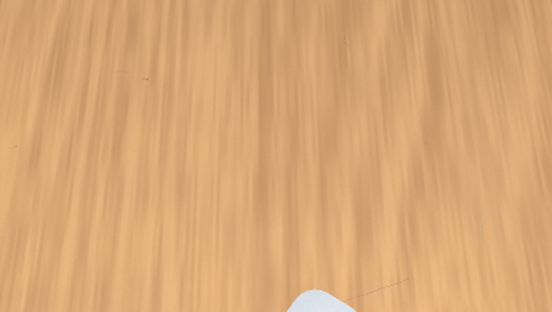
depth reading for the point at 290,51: 32 cm.
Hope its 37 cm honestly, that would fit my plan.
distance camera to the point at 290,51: 32 cm.
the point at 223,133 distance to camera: 30 cm.
